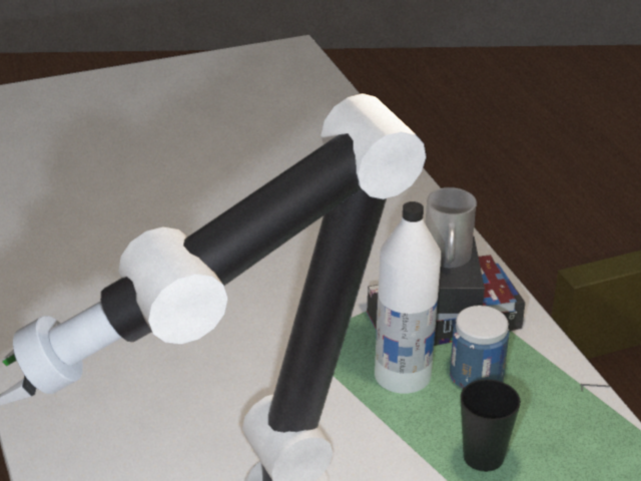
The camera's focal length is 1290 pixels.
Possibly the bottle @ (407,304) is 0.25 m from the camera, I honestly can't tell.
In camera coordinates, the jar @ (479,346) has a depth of 1.91 m.
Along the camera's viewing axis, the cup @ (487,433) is 1.77 m out.
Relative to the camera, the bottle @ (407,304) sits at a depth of 1.86 m.
